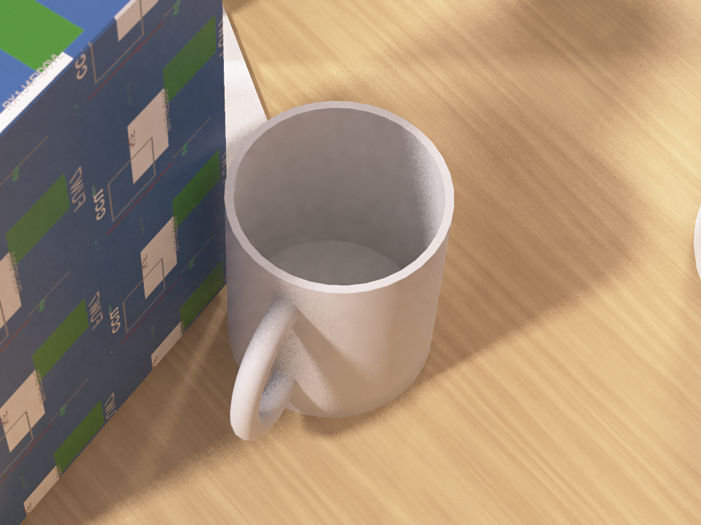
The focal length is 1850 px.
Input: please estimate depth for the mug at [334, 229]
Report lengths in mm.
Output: Approximately 719 mm
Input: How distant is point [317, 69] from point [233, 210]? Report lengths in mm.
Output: Approximately 163 mm
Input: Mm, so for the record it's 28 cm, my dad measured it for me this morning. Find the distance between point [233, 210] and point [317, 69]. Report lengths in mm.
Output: 280 mm
